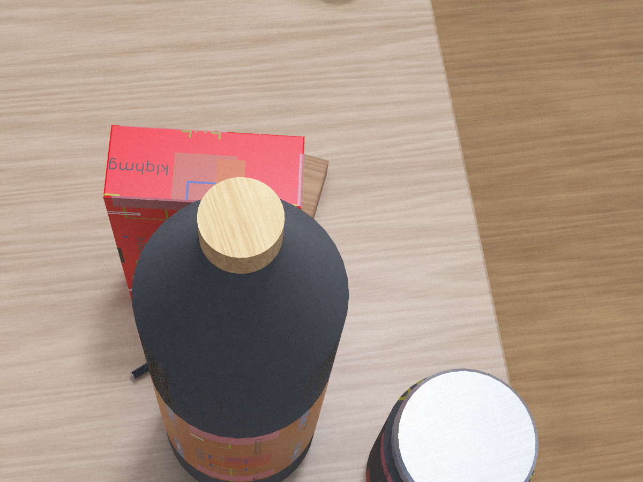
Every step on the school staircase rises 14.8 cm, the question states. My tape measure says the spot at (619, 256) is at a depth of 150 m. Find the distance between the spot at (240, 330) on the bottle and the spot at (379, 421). 27.9 cm.
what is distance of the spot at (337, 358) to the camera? 70.5 cm.
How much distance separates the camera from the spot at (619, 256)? It looks closer to 147 cm, so I'd double-check that 150 m.
